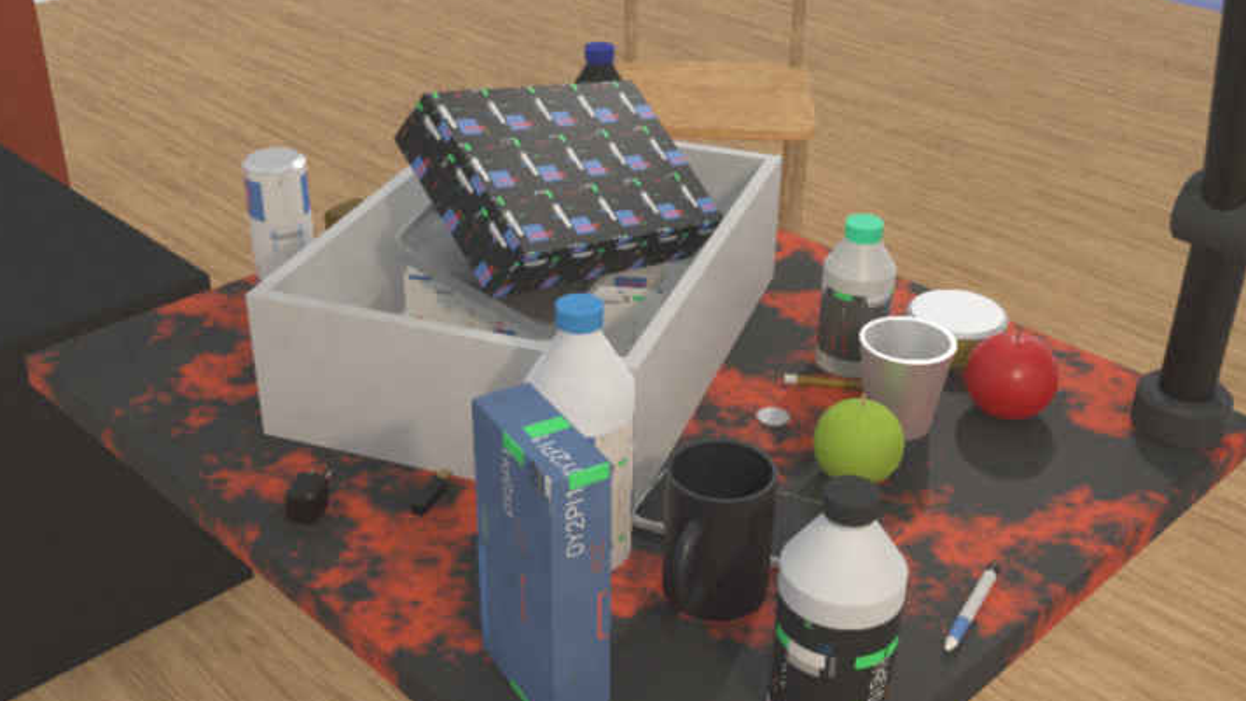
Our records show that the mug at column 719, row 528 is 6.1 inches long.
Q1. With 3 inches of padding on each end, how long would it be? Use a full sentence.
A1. That would be 12.1 inches.

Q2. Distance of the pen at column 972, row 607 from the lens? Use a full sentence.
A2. The pen at column 972, row 607 is at a depth of 48.6 inches.

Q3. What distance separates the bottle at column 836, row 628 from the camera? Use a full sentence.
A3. The camera is separated from the bottle at column 836, row 628 by 40.5 inches.

